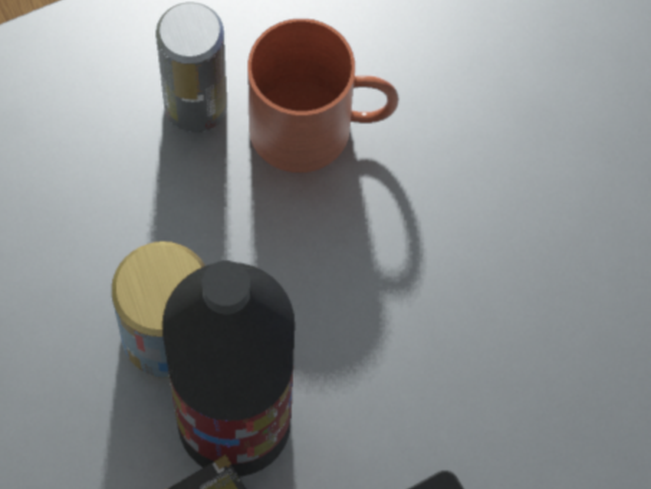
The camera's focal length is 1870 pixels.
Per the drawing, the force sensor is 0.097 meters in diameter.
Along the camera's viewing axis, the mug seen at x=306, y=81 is 1.55 meters out.
